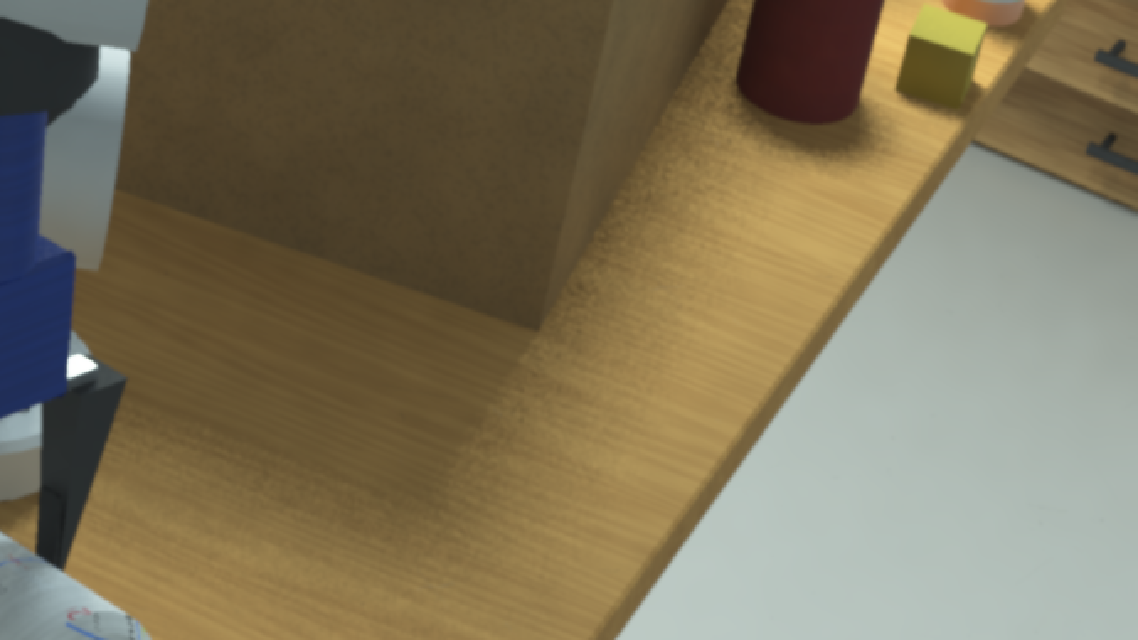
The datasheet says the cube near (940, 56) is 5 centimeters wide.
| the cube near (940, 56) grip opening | 5 centimeters |
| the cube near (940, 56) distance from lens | 372 centimeters |
